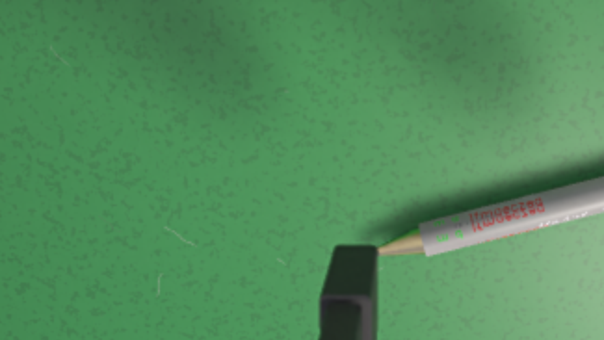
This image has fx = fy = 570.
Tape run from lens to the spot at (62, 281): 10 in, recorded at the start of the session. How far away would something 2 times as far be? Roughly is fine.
20 in
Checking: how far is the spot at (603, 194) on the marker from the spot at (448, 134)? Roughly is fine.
2 in
